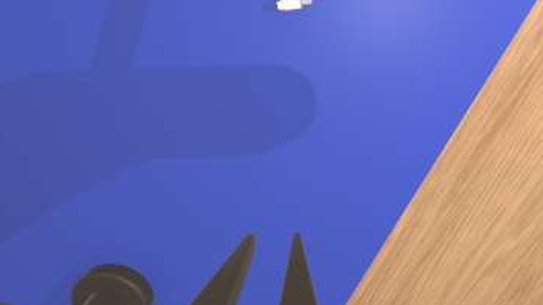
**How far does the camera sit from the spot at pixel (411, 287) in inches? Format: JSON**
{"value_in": 53}

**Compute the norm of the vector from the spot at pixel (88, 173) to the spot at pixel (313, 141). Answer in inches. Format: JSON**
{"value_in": 10}

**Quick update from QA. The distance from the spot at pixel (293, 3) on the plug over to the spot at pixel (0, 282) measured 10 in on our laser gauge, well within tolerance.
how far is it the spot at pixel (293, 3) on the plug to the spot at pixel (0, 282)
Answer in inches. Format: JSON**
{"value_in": 10}

